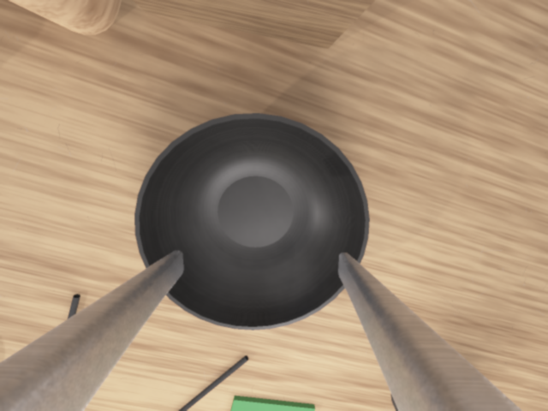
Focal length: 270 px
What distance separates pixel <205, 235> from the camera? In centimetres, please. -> 22.2
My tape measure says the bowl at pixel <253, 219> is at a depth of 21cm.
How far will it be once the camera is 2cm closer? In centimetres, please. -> 19
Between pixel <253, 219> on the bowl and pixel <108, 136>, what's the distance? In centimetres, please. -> 12
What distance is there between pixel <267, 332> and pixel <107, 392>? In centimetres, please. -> 17.1
